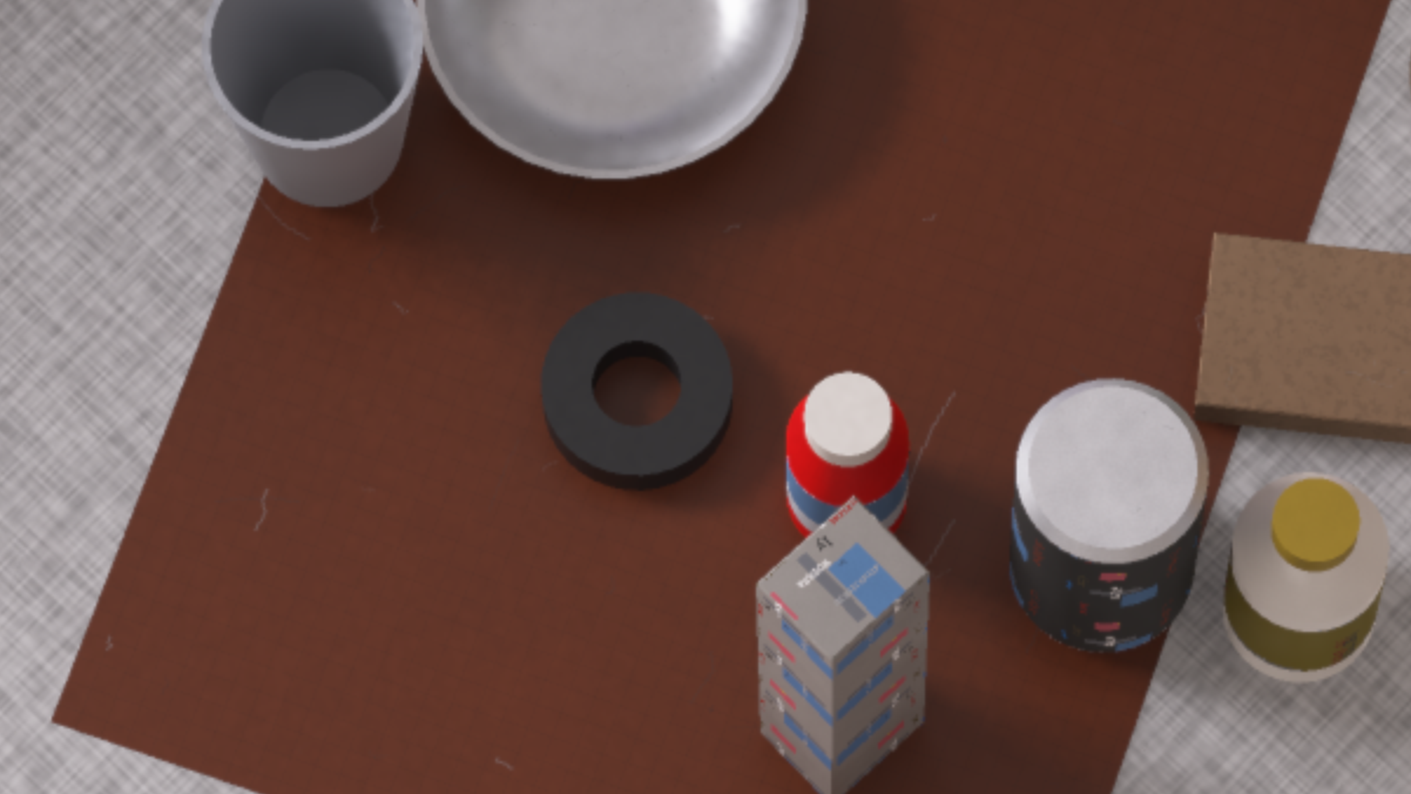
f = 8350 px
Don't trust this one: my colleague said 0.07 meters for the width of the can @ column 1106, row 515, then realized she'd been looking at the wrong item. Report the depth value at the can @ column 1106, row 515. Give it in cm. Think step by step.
Real span ≈ 6.5 cm
Opposite edges: (1012, 506), (1201, 525)
Span in the image = √((1201 - 1012)² + (525 - 506)²) = 190 px
Depth = focal length × real span / span in the image = 8350 × 6.5 / 190 = 285.7 cm
